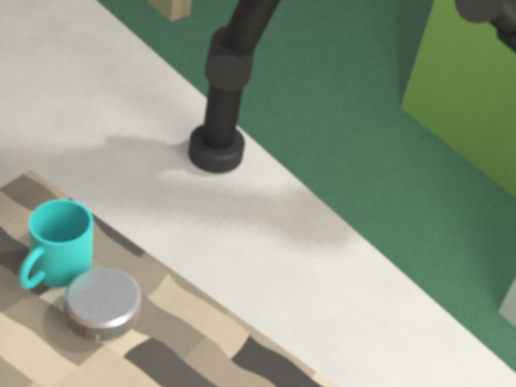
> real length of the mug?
I make the mug about 10cm.
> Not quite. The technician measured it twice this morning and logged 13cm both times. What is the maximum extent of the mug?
13cm.
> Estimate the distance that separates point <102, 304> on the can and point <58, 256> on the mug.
9.9cm
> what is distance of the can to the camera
The camera is 133.3cm from the can.
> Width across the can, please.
10.7cm
